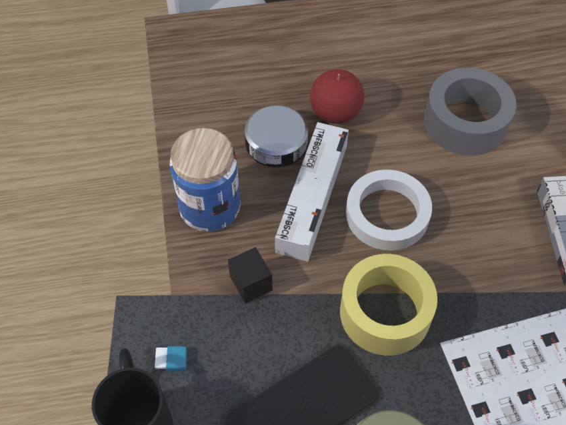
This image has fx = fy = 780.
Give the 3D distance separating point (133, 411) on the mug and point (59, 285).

111.4 cm.

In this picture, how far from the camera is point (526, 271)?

96.6 cm.

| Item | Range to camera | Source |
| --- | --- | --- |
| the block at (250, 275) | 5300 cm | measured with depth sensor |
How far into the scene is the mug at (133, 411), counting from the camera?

86.8 cm.

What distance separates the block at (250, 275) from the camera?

Roughly 91.3 cm. The 5300 cm figure must have the wrong number or unit.

